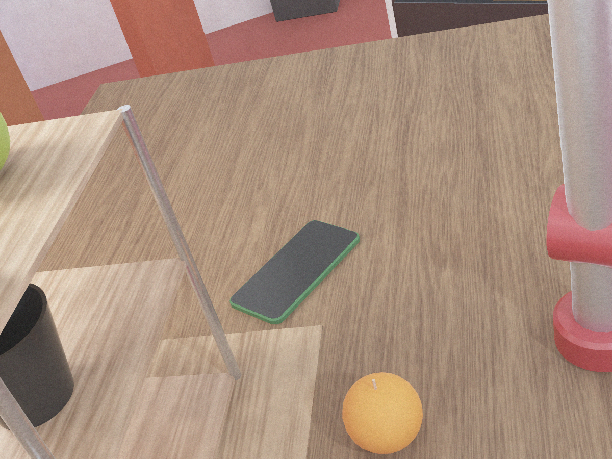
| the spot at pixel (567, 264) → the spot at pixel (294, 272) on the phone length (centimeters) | 28.2 |
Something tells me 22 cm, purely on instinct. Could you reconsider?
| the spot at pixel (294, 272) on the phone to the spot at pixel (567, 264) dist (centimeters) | 28.2 |
